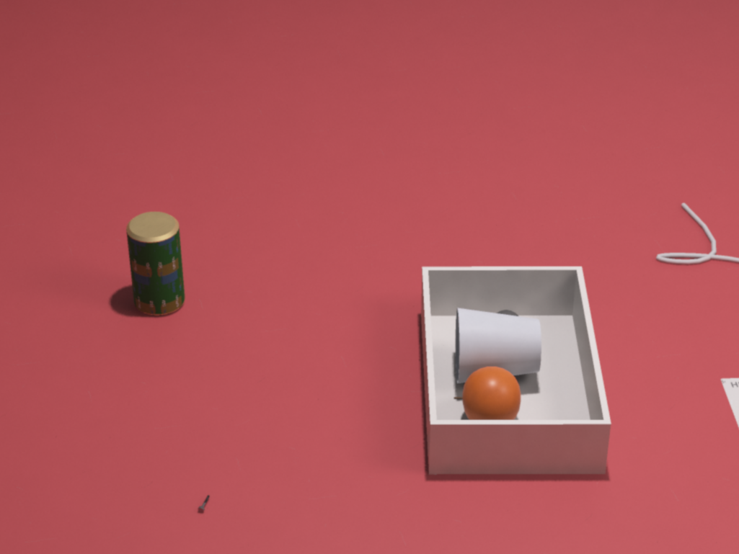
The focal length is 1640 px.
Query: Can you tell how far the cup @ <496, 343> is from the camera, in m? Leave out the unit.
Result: 1.94
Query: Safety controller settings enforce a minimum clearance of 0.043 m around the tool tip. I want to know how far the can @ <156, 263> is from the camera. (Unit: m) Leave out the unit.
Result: 2.05
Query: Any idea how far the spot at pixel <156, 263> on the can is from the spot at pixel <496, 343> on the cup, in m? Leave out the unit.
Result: 0.44
